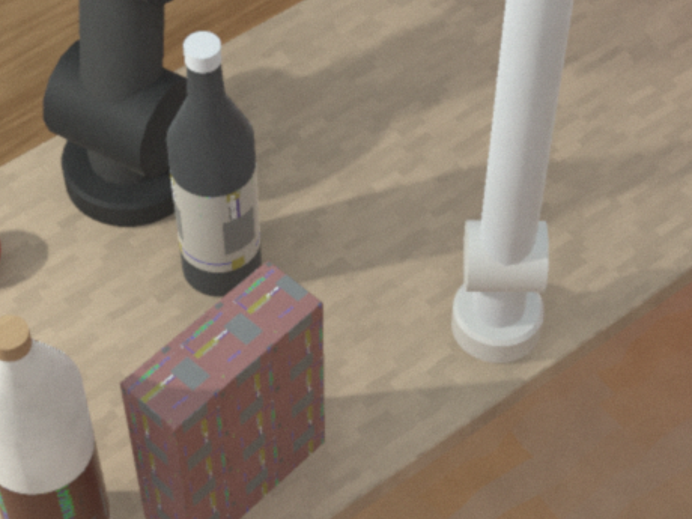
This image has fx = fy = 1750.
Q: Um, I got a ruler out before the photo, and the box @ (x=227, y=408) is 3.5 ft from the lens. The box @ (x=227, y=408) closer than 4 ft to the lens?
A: yes
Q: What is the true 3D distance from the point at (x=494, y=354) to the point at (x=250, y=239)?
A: Measured point to point, the point at (x=494, y=354) and the point at (x=250, y=239) are 0.6 ft apart.
